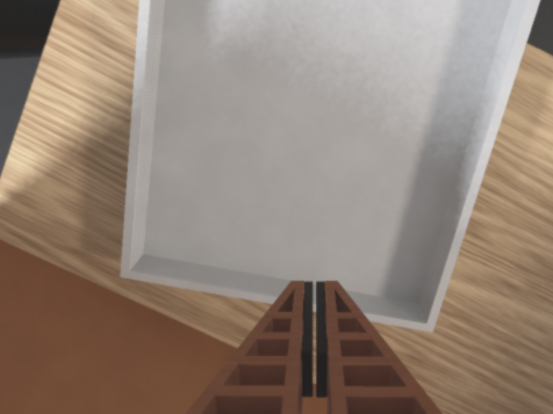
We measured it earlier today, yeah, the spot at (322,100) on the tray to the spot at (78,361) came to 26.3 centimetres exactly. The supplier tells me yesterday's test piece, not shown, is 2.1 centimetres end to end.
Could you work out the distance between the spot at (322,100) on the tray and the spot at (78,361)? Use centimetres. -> 26.3 cm
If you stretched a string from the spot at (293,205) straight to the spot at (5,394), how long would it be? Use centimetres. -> approx. 23.1 cm
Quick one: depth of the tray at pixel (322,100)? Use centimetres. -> approx. 35.2 cm
